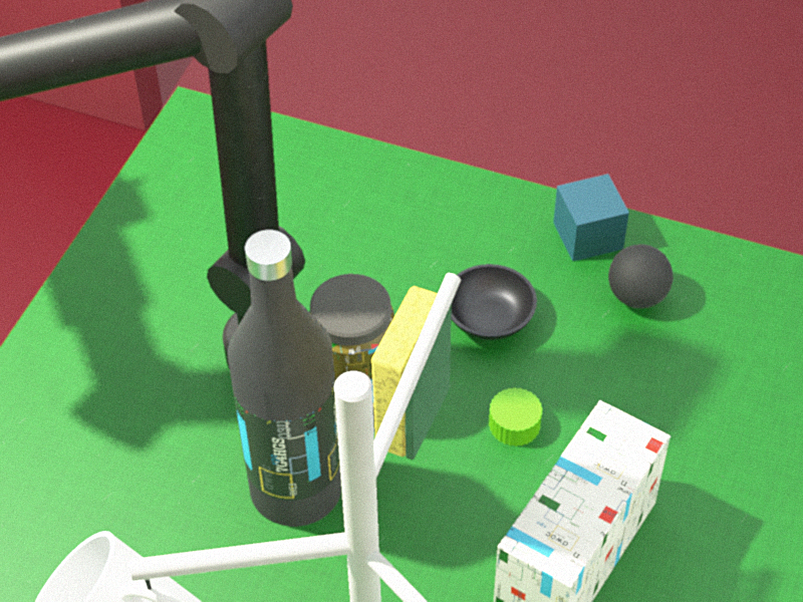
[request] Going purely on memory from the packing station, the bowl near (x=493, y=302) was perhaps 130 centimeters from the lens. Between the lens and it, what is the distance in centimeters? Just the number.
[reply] 139.3
